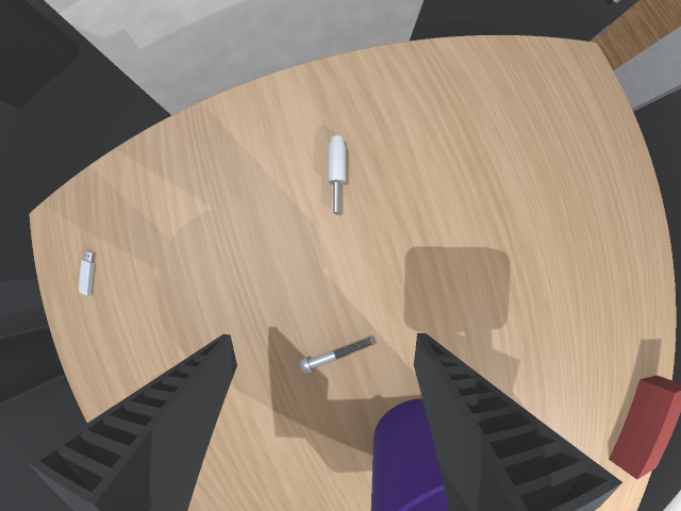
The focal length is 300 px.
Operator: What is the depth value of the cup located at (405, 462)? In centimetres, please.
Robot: 10.4 cm
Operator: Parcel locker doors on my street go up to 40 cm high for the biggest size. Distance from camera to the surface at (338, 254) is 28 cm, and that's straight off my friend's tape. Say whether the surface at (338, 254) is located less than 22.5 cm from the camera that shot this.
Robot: no
